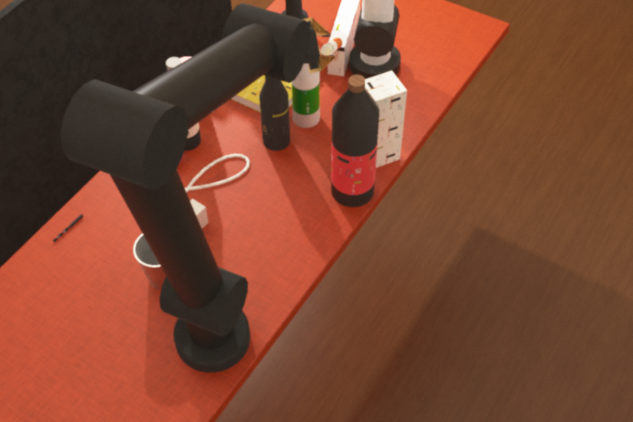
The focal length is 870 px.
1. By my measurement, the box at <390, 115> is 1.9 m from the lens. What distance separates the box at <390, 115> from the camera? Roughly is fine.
1.9 m
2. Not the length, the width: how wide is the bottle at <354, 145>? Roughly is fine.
0.1 m
